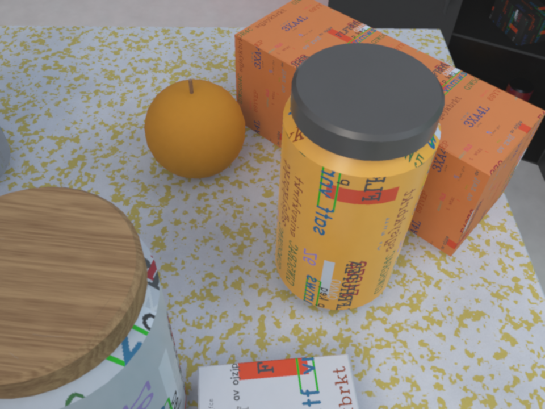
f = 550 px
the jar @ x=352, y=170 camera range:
23.4 centimeters
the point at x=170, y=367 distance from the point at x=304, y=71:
14.1 centimeters
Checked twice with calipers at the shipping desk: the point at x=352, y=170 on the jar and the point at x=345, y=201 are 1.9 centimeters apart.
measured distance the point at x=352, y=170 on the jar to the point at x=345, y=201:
1.9 centimeters
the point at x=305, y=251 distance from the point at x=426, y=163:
7.9 centimeters
